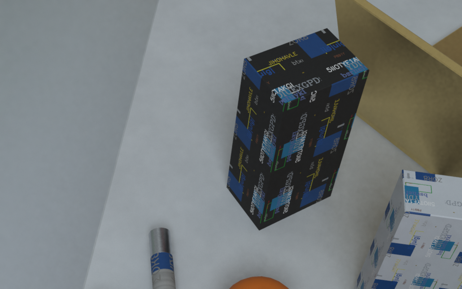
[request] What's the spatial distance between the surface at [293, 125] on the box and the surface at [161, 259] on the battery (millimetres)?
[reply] approximately 177 mm
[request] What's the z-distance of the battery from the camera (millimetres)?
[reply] approximately 706 mm
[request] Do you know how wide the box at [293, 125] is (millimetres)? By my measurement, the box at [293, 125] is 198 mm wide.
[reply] 198 mm
